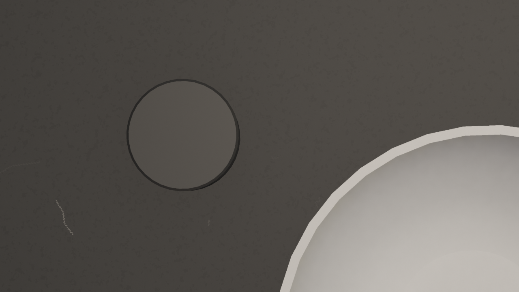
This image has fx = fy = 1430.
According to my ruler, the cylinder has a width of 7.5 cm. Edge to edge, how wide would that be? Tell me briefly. In reality, the cylinder is 7.5 cm wide.
